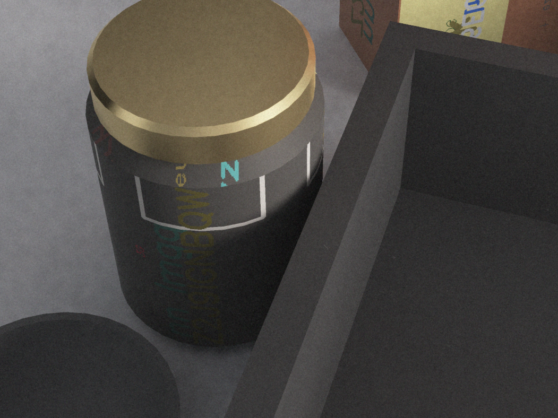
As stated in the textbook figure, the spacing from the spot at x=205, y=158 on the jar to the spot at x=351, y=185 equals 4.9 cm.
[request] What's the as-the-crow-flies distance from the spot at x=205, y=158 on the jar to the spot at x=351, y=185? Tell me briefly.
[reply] It's 4.9 cm, as stated.
